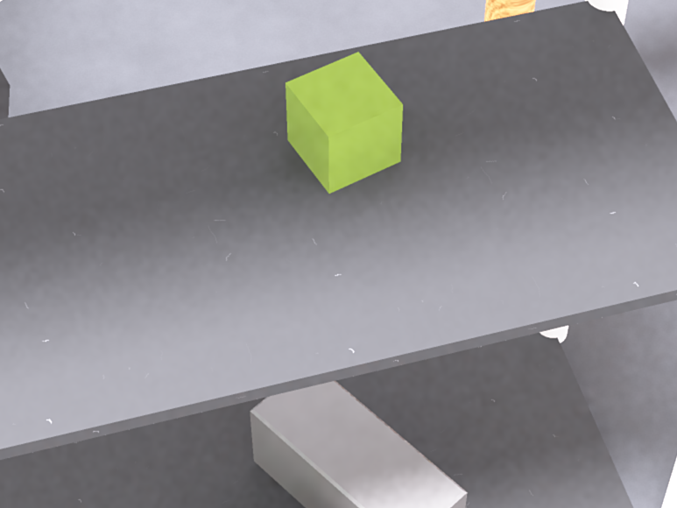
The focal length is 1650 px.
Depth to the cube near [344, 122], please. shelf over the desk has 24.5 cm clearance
Approximately 61.2 cm.
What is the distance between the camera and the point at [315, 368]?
Approximately 58.3 cm.
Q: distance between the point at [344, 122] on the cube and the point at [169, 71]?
Approximately 42.1 cm.
